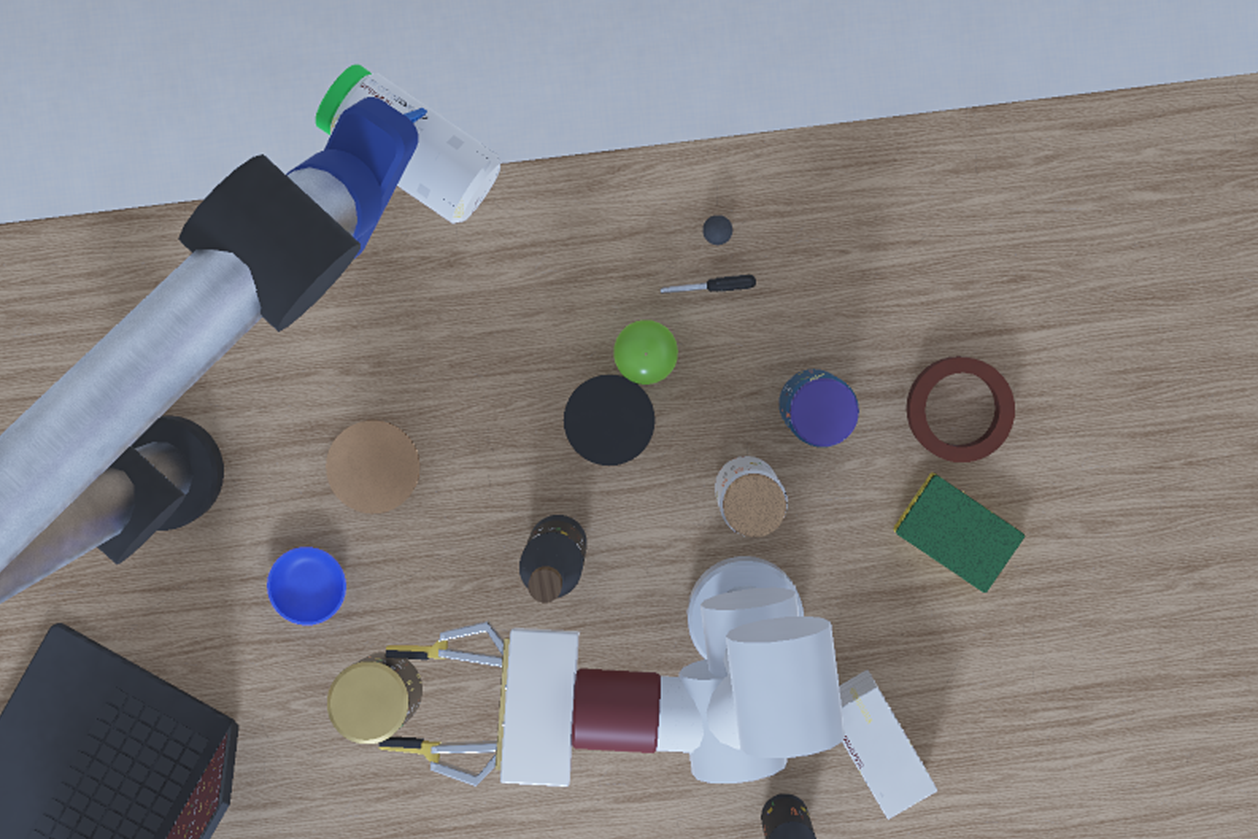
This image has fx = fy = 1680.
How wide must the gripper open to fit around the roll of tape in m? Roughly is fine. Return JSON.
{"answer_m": 0.1}
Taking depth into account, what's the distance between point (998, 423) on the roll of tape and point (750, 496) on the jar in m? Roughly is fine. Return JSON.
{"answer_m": 0.3}
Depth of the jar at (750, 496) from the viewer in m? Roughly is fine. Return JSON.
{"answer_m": 1.6}
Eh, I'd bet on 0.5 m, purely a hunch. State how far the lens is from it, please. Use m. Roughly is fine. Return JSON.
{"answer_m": 1.6}
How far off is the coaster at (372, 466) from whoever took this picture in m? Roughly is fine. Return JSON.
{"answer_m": 1.7}
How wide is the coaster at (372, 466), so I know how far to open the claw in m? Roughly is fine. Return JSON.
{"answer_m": 0.1}
